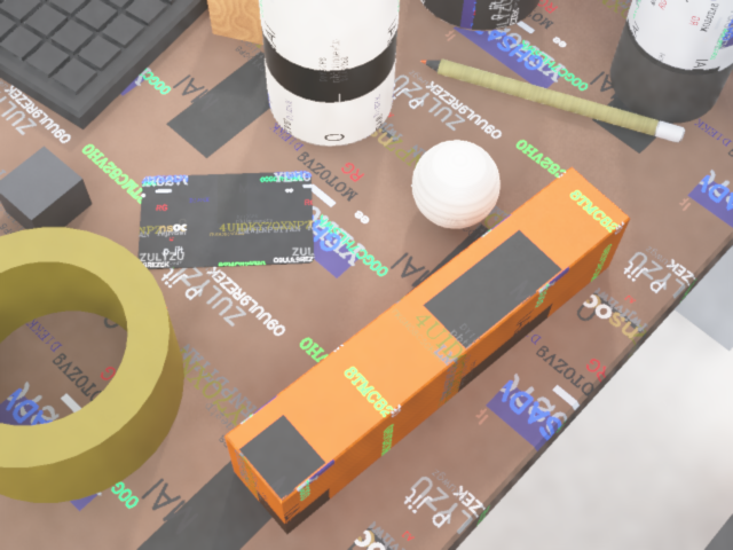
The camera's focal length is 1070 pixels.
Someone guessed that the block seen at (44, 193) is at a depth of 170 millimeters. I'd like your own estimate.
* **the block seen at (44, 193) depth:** 511 millimeters
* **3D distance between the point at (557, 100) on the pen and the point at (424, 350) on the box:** 186 millimeters
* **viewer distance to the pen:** 564 millimeters
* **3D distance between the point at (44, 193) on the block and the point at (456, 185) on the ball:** 197 millimeters
